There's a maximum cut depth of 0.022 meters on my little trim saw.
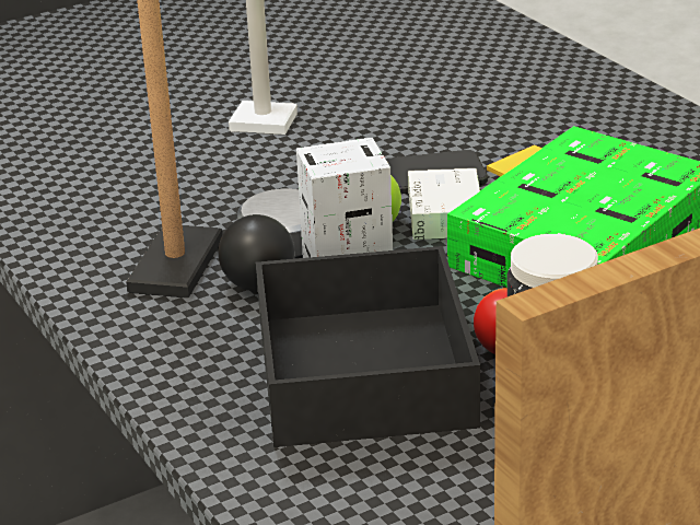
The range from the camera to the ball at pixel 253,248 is 1.4 meters.
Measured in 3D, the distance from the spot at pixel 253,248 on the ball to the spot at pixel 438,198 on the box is 0.2 meters.
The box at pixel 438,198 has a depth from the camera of 1.6 meters.
